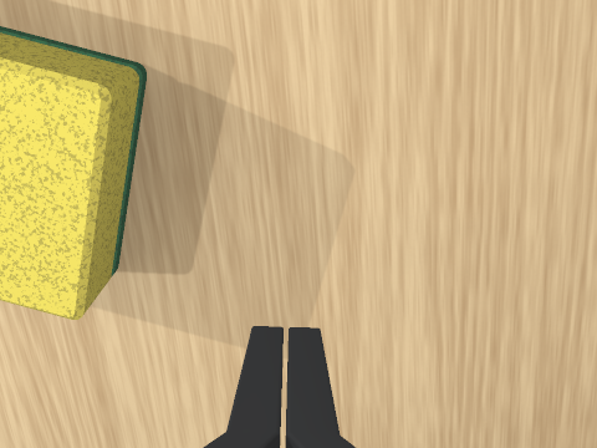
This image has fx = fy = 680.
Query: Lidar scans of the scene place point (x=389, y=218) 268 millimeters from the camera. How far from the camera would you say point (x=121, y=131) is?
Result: 239 millimeters
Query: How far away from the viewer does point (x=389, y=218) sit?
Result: 268 millimeters
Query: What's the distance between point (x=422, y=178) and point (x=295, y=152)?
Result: 49 millimeters
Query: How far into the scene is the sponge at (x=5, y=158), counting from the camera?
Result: 228 millimeters
